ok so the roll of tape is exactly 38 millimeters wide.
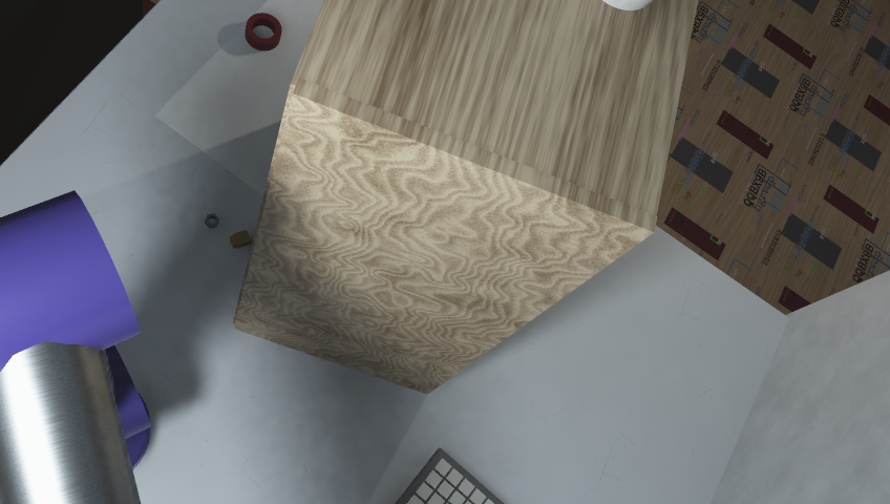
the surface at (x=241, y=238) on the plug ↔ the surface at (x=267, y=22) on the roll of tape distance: 265 millimeters.
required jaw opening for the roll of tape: 38 millimeters.
